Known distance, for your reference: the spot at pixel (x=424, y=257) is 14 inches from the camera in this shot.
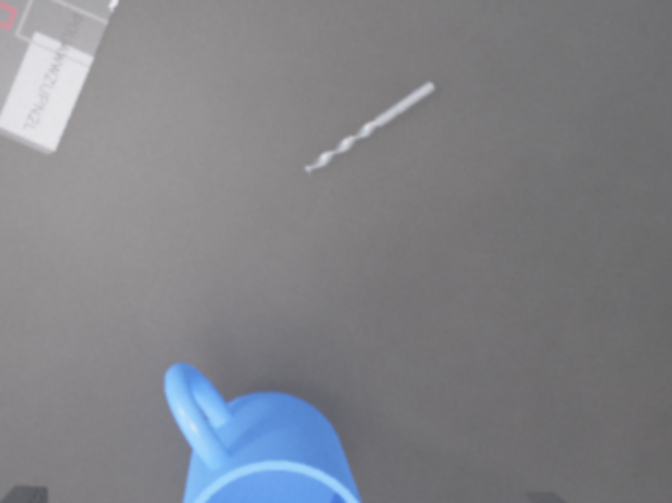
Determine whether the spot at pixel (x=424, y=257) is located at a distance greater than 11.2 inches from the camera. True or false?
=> true
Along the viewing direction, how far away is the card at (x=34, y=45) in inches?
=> 12.5 inches
